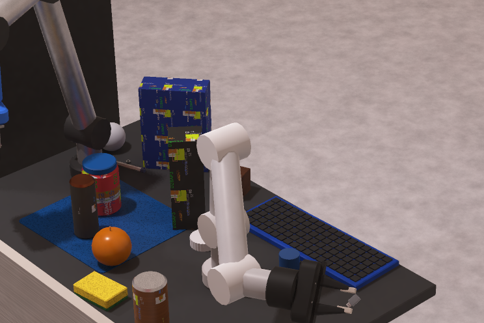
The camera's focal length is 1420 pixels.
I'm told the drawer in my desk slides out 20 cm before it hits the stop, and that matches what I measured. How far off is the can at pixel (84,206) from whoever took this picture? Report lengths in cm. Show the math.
Physical size ≈ 14.1 cm
Opposite edges: (81, 173), (87, 238)
Apparent size = sqrt((87 - 81)^2 + (238 - 173)^2) = 65 px
Distance from the camera = focal length * physical size / apparent size = 1420 * 14.1 / 65 = 308.0 cm
